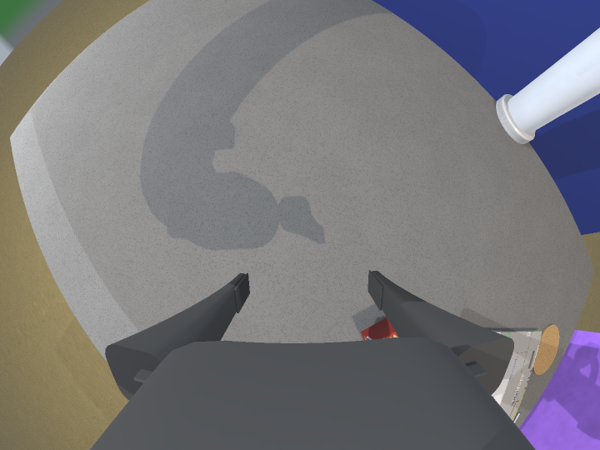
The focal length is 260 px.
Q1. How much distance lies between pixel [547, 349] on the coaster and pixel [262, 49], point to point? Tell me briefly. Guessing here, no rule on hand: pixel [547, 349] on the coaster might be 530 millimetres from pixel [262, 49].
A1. About 651 millimetres.

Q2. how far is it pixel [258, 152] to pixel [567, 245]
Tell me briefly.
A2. Roughly 550 millimetres.

